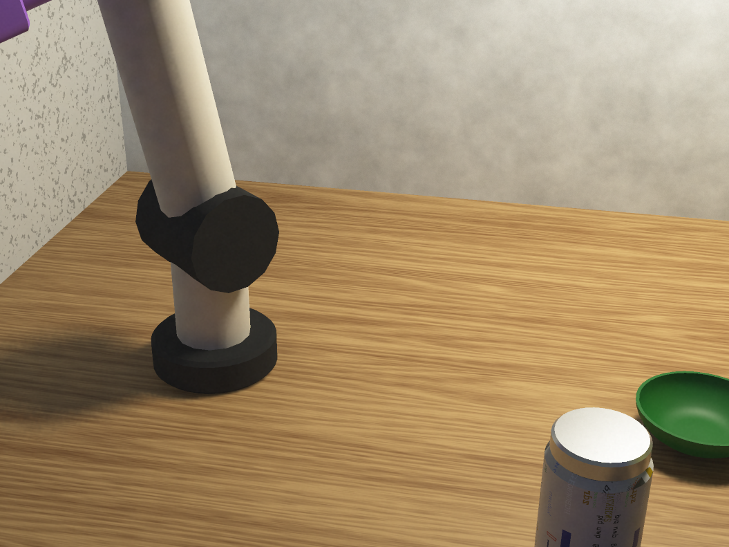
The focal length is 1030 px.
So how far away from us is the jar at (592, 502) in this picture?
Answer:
0.656 metres
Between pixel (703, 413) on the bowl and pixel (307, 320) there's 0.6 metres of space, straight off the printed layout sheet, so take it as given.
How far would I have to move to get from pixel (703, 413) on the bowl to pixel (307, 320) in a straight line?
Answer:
0.6 metres
